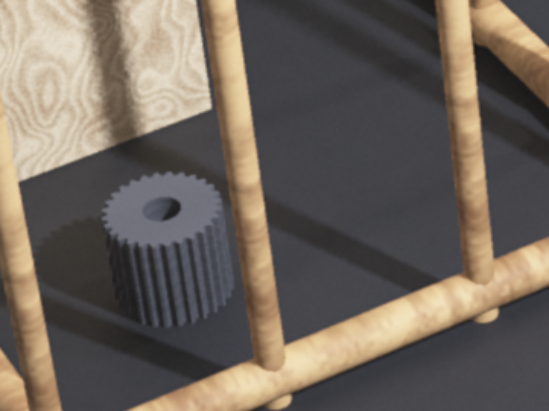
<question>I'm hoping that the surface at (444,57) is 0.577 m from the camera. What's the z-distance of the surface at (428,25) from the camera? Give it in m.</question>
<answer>0.936 m</answer>
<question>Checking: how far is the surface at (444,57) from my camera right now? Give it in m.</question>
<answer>0.801 m</answer>
